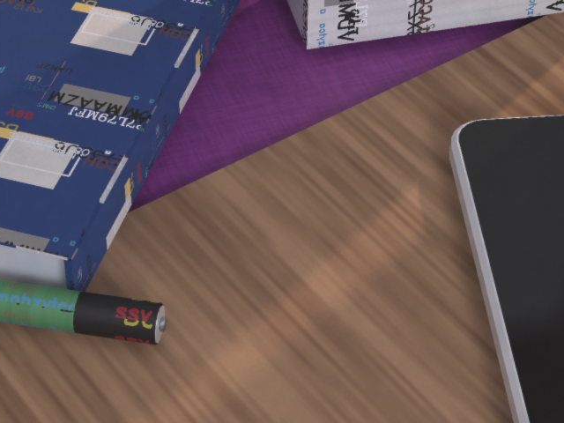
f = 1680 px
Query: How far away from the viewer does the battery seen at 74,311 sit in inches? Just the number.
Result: 16.3
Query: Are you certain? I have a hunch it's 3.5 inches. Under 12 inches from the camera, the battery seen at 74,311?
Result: No
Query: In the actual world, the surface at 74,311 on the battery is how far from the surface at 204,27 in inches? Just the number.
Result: 4.4
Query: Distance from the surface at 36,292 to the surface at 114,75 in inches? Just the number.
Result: 3
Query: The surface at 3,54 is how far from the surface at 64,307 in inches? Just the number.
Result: 3.6
